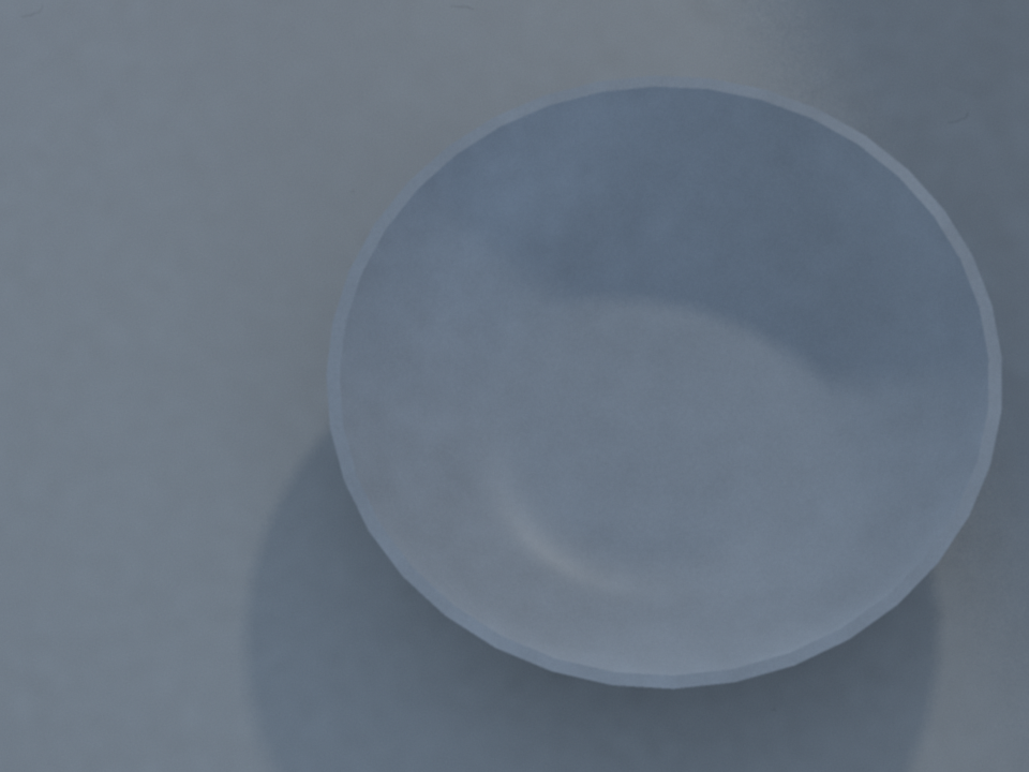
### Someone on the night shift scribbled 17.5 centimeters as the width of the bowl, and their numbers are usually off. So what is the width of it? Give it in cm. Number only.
15.3

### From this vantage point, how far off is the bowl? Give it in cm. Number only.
65.2

